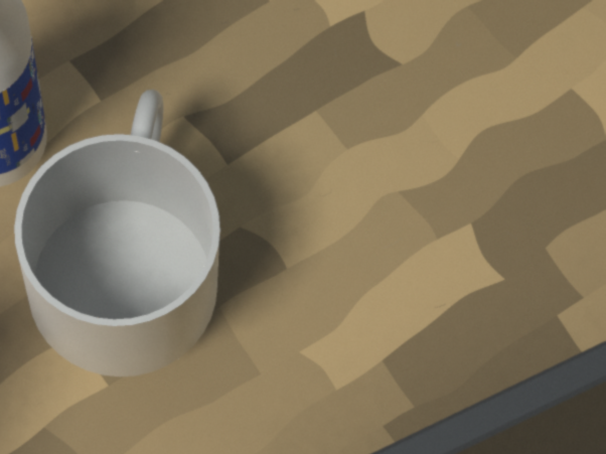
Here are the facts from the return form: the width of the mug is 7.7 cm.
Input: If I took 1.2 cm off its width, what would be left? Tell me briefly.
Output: That comes to 6.5 cm.
